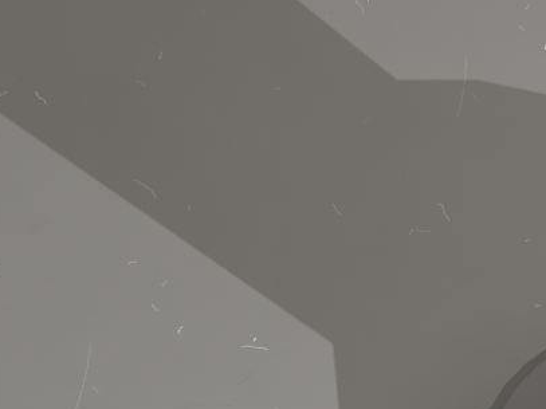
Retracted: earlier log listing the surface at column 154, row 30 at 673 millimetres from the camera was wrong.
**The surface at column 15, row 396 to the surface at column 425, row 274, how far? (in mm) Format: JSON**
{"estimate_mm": 147}

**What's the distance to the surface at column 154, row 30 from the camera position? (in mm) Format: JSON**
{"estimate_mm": 842}

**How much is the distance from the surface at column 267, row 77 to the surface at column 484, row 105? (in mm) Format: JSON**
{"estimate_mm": 79}

